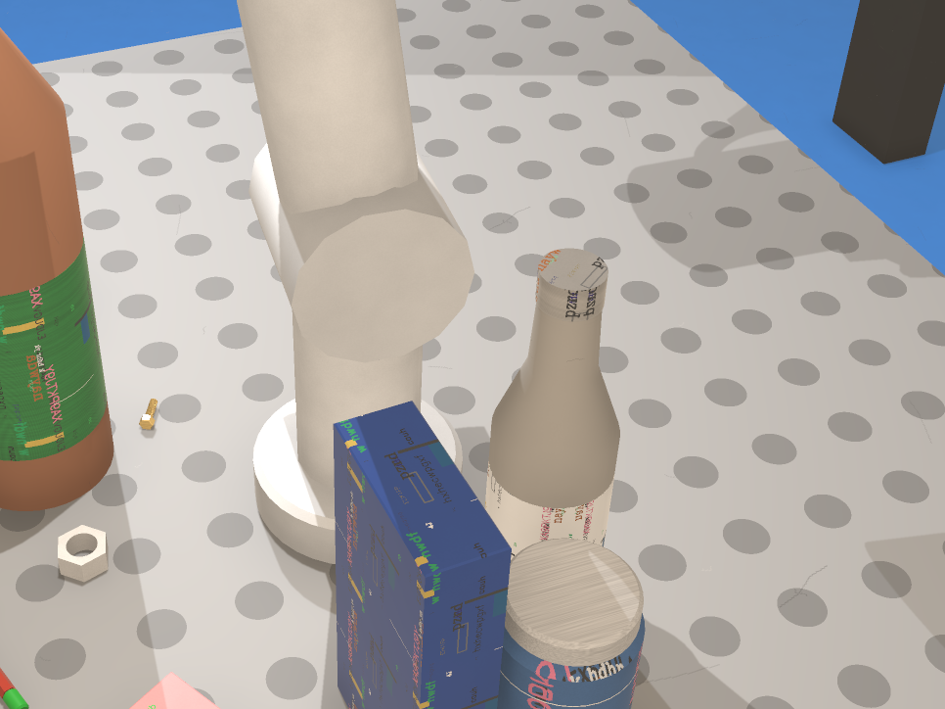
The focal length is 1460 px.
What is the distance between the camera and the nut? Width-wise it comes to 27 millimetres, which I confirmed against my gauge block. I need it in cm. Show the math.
Real size = 2.7 cm (your figure)
Edges: (58, 553), (108, 553)
Size in the image = 108 - 58 = 50 px
Depth = focal length * real size / size in the image = 1460 * 2.7 / 50 = 78.8 cm
